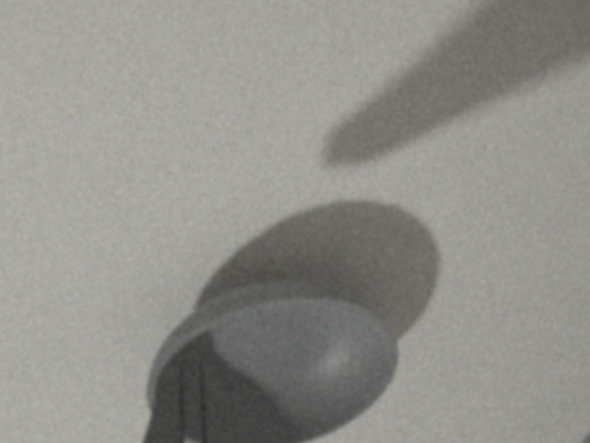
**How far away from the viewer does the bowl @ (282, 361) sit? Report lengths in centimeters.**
21.5 cm

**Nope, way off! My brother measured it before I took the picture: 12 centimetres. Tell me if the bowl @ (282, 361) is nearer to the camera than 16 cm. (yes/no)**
yes

